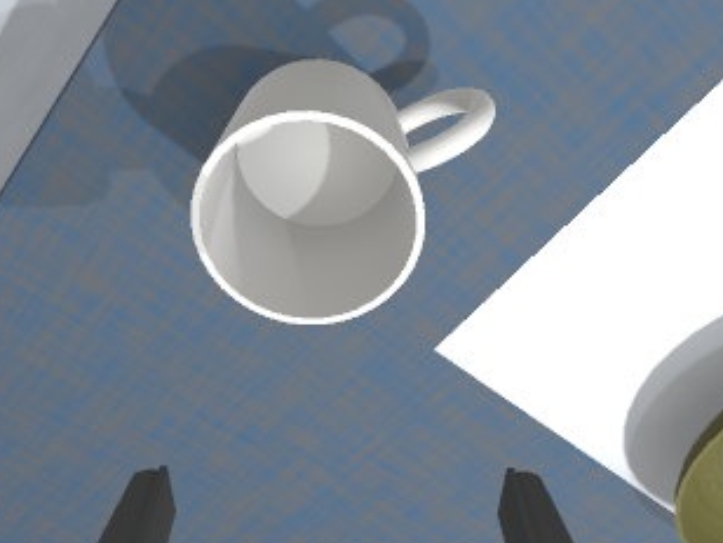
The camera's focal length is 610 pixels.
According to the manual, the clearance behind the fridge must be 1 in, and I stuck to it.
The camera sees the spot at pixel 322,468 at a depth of 15.9 in.
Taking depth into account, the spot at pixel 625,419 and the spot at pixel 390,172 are 8.8 in apart.
